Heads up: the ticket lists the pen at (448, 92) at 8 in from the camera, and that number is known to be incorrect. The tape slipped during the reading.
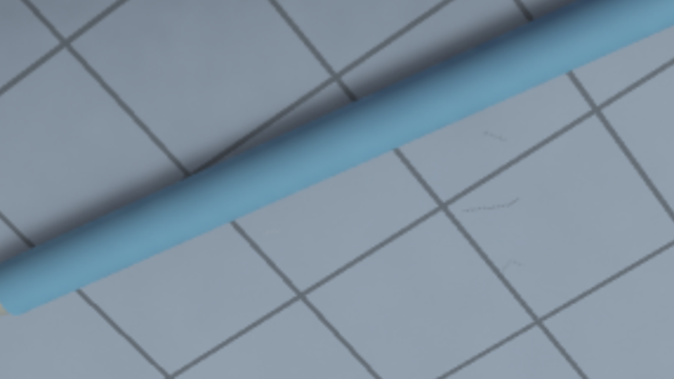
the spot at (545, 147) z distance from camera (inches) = 7
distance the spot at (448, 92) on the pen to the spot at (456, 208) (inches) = 0.9
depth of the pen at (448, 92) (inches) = 6.5
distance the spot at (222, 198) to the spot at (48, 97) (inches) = 1
